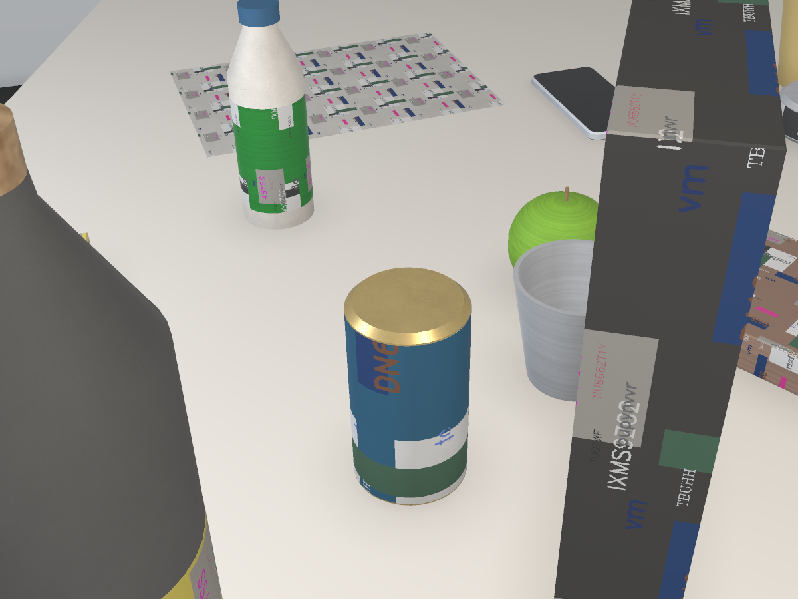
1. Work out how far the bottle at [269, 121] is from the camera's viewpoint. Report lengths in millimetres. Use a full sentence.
The depth of the bottle at [269, 121] is 748 mm.
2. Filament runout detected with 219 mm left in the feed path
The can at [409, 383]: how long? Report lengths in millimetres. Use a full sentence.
The longest visible dimension of the can at [409, 383] is 132 mm.
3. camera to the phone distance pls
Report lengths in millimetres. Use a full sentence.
The range from the camera to the phone is 974 mm.
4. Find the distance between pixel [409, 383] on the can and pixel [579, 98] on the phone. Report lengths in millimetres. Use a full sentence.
Measured in 3D, the distance from pixel [409, 383] on the can to pixel [579, 98] on the phone is 554 mm.
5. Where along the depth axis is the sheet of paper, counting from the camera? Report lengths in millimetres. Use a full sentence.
The sheet of paper is at a depth of 1020 mm.
